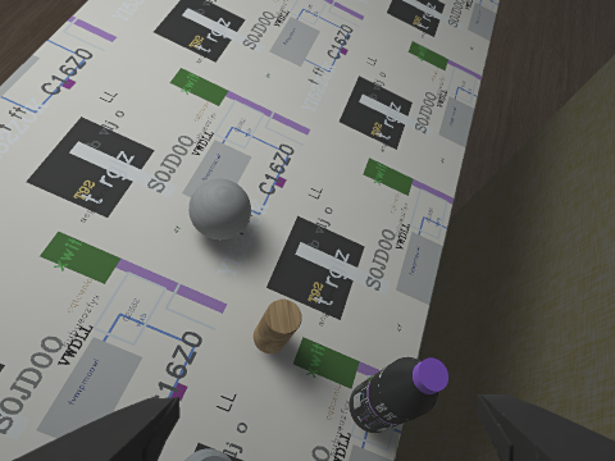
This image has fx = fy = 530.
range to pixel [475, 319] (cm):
129.9
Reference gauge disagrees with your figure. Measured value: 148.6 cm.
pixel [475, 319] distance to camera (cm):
148.6
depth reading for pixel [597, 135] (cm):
127.2
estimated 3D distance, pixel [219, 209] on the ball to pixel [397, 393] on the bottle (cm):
31.2
